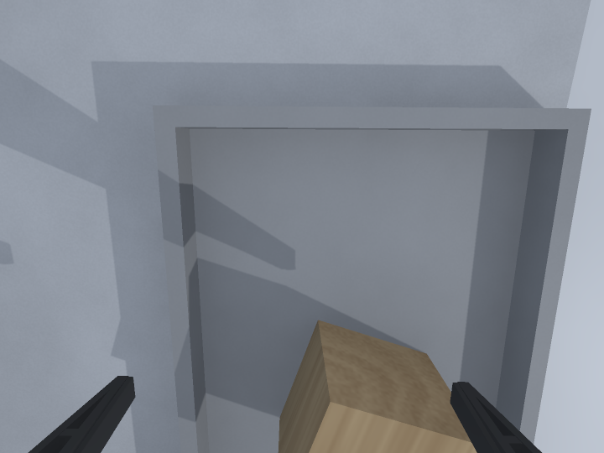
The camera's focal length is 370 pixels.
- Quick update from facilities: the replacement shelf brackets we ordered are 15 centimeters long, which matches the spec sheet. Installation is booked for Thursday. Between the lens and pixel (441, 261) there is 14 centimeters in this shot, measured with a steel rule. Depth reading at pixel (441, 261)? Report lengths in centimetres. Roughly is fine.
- 14 centimeters, as you mentioned.
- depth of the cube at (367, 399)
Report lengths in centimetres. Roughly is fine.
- That's 11 centimeters.
